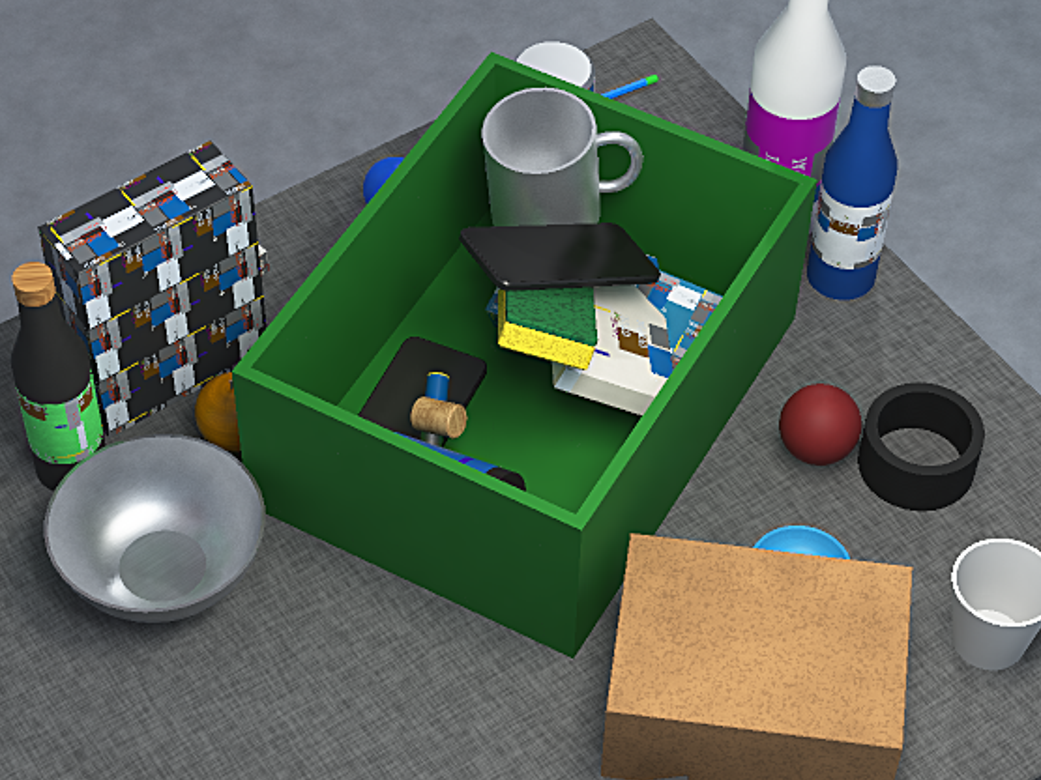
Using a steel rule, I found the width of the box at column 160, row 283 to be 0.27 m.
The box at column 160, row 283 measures 0.27 m across.
